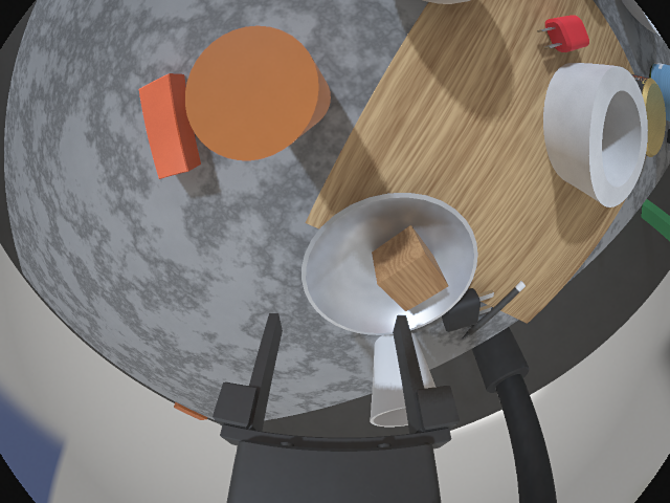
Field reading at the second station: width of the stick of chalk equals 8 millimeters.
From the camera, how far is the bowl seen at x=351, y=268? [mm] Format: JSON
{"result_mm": 191}

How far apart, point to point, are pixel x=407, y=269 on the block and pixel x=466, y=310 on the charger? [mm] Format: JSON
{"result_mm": 98}

